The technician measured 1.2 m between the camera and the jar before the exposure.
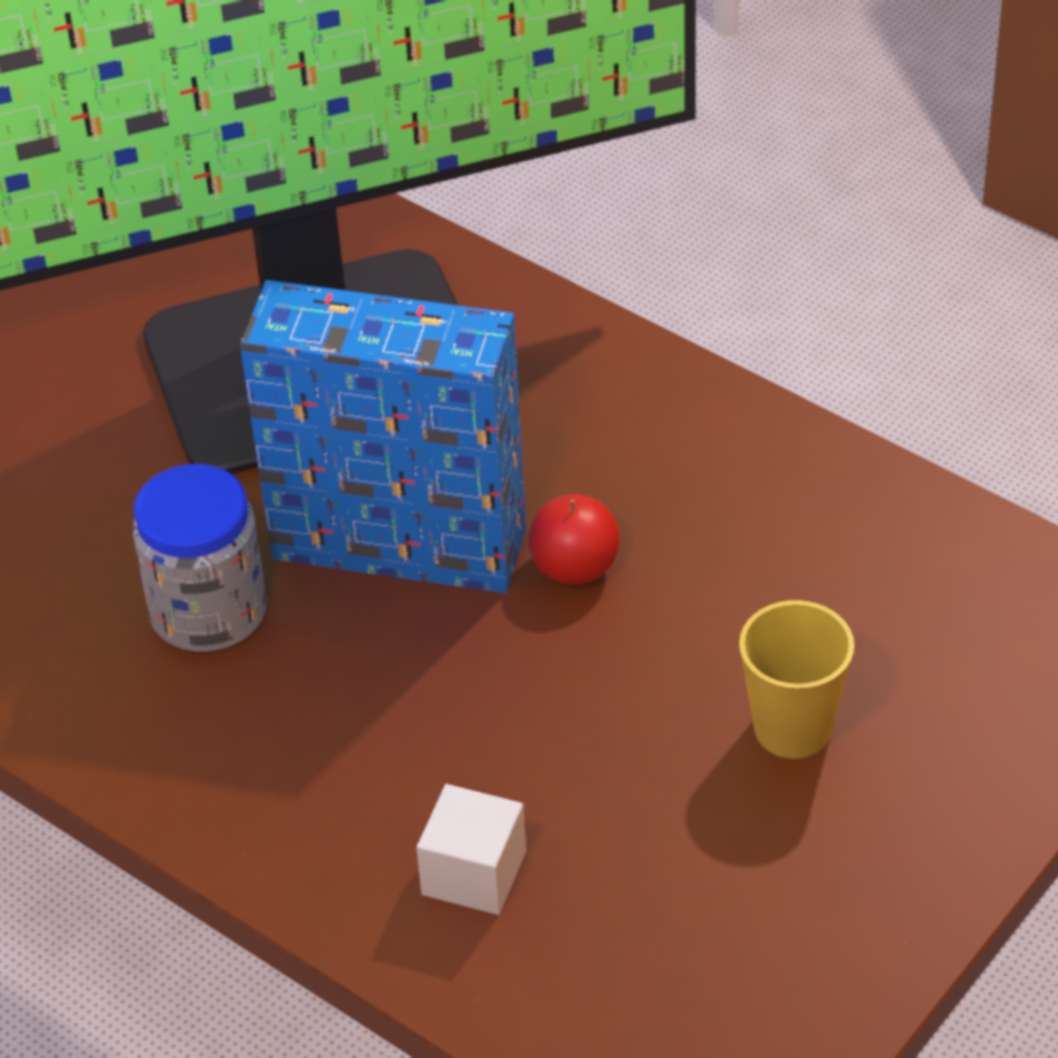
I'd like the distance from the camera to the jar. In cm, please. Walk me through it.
Depth = 120.0 cm (your figure)
Answer: 120.0 cm
